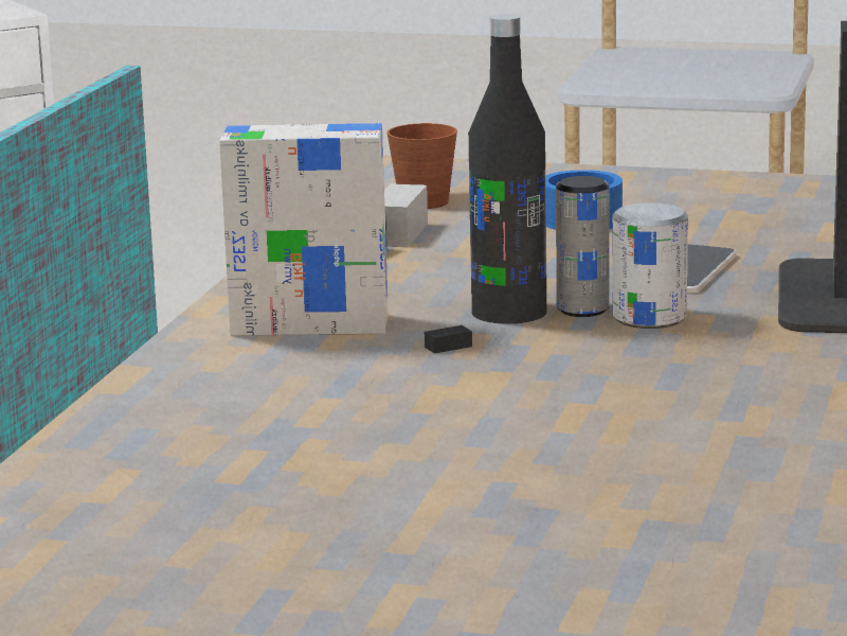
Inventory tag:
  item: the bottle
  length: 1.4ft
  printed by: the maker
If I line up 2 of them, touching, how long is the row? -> 2.8ft.
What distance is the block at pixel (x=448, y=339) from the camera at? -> 10ft.
